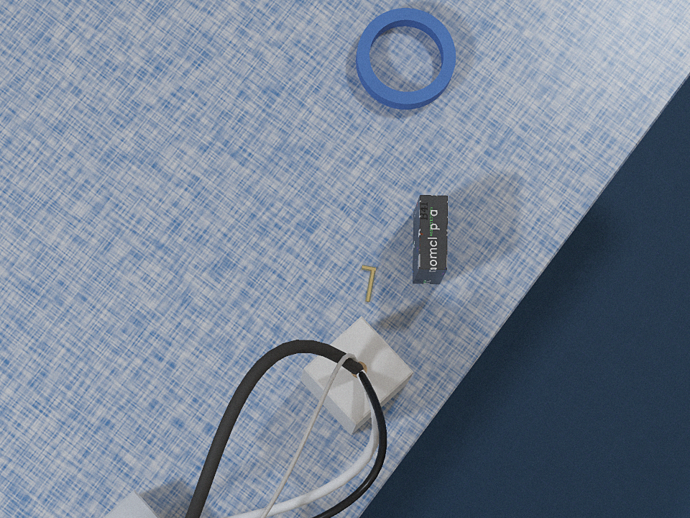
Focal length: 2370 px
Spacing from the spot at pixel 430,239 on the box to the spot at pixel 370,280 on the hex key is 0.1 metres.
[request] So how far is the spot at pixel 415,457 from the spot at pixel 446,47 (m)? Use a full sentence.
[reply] Taking depth into account, the spot at pixel 415,457 and the spot at pixel 446,47 are 0.73 metres apart.
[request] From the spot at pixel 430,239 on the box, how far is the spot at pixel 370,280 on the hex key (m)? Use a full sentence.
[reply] The segment joining the spot at pixel 430,239 on the box and the spot at pixel 370,280 on the hex key has a length of 0.1 metres.
